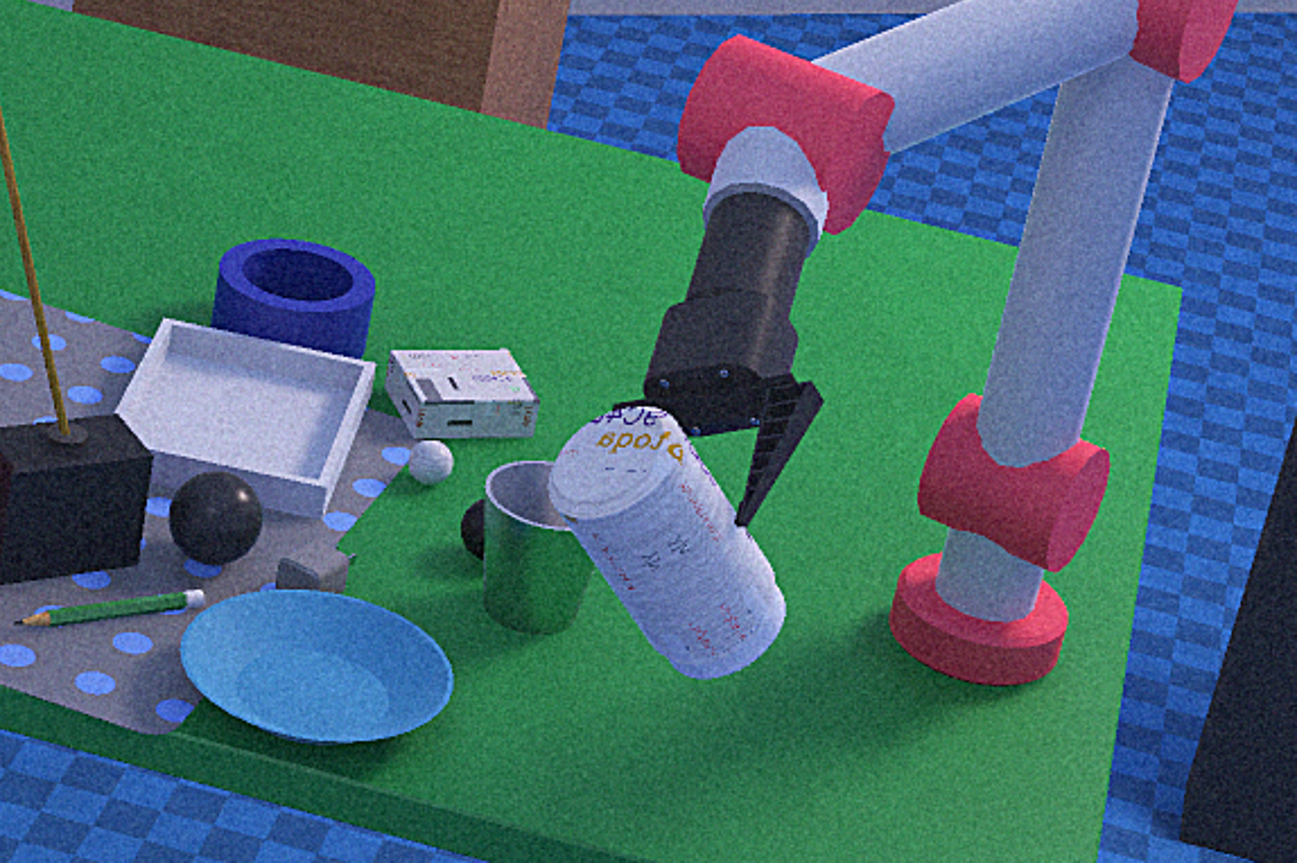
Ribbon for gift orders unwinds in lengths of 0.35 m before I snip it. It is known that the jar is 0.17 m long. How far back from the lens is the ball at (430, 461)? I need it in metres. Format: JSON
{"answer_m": 2.77}
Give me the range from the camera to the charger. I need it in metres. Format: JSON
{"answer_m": 2.59}
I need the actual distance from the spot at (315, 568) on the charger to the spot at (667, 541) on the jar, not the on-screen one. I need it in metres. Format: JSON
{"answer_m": 0.58}
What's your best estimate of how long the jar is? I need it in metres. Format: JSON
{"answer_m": 0.17}
